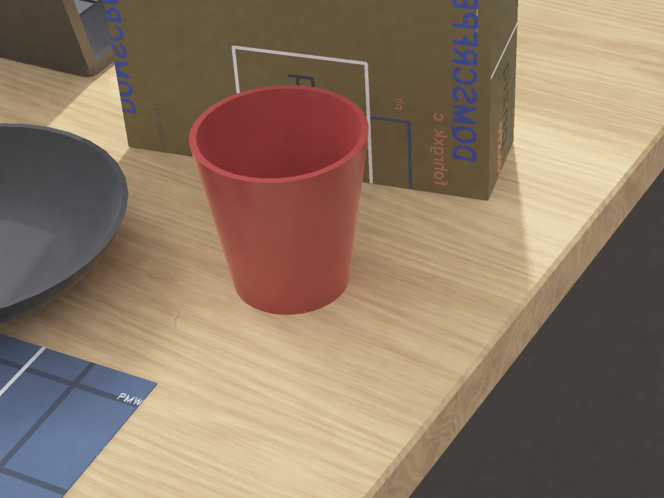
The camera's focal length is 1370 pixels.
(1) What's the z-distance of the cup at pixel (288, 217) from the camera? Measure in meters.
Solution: 0.569
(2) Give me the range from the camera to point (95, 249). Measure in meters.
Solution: 0.601
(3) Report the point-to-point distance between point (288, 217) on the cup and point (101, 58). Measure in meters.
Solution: 0.266
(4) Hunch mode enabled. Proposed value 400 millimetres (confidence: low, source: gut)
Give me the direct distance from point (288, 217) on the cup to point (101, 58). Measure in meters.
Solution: 0.266
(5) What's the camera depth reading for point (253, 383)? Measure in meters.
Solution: 0.577
